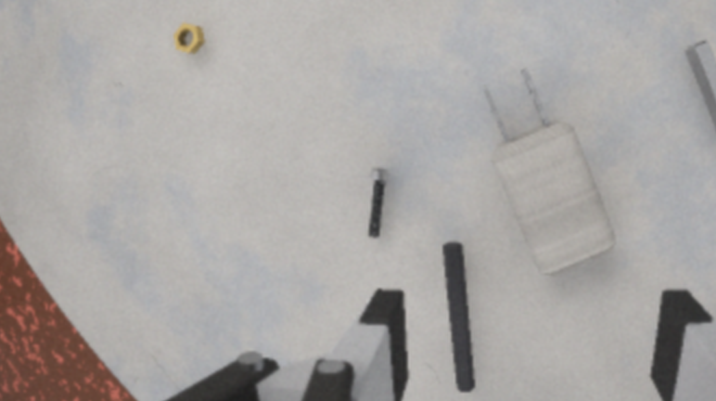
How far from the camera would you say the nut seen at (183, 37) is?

17.4 cm

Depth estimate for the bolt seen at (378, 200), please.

16.6 cm

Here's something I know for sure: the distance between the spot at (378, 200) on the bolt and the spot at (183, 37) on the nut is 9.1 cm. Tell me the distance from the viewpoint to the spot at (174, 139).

18.5 cm

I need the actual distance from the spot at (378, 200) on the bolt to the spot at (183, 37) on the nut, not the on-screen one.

9.1 cm

